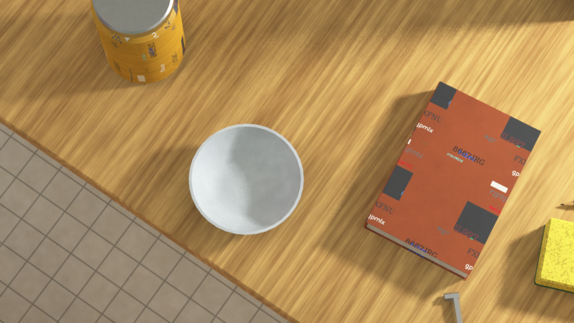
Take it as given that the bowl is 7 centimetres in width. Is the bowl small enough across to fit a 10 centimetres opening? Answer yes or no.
Yes

